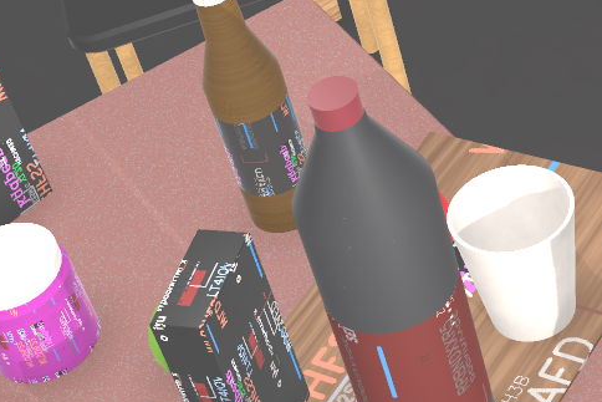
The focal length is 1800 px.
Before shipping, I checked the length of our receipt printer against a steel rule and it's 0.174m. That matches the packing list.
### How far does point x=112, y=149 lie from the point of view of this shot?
approximately 1.548m

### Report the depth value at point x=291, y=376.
approximately 1.25m

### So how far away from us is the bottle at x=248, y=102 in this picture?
approximately 1.331m

